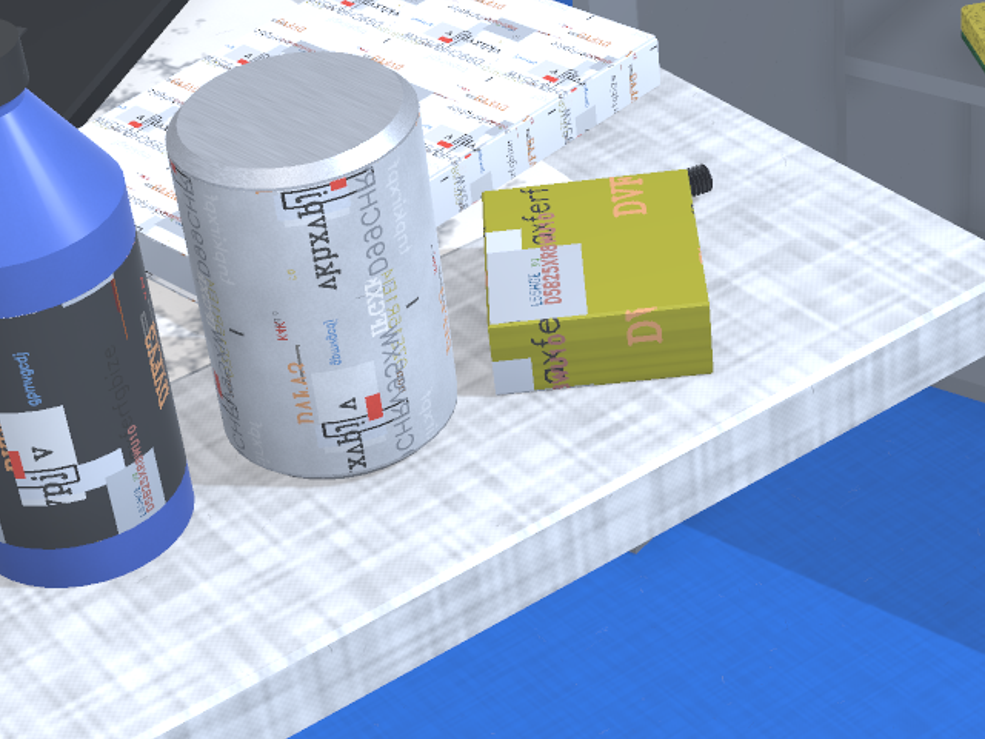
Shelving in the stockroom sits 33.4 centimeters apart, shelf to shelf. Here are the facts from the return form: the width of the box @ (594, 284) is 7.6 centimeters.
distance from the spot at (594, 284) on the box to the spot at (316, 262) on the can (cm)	12.5
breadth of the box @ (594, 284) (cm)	7.6
